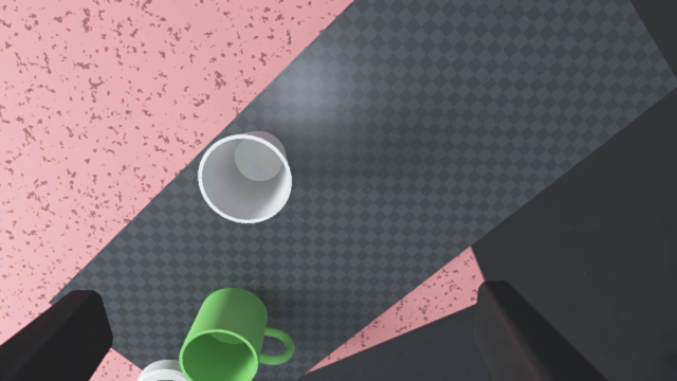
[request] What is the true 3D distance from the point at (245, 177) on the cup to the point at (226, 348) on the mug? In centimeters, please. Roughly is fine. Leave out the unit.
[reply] 22
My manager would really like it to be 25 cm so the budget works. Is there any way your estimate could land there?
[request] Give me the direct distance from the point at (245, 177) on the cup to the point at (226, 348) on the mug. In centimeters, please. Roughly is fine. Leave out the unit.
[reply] 22
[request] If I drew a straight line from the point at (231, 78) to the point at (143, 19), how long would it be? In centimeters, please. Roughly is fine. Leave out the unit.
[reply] 10
